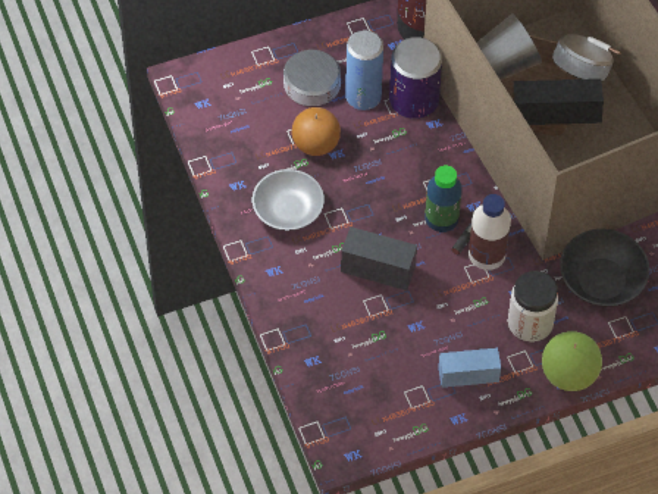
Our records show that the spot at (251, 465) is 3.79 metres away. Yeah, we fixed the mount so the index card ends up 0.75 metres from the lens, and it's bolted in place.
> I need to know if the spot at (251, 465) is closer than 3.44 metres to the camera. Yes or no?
No
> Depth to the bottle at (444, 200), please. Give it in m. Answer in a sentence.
The depth of the bottle at (444, 200) is 2.98 metres.
